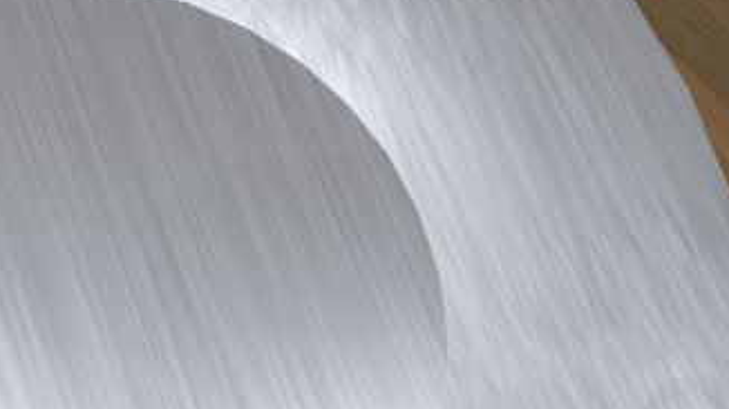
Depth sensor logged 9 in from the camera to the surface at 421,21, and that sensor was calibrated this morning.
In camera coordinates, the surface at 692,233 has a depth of 8 in.
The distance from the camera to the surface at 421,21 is 9 in.
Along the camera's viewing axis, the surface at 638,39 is 9 in out.
